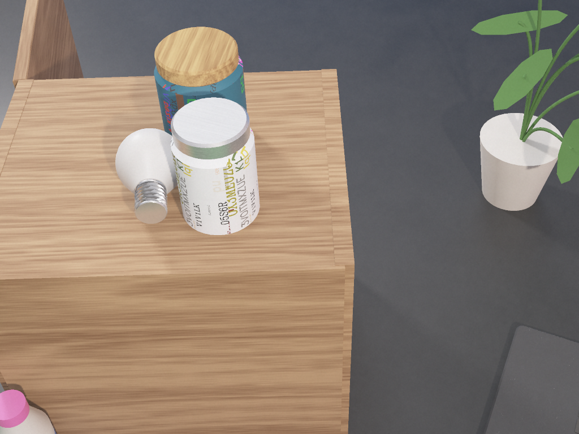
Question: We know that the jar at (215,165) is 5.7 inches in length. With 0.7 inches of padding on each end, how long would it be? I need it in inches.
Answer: 7.1 inches

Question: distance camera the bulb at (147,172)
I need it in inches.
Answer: ~33.8 inches

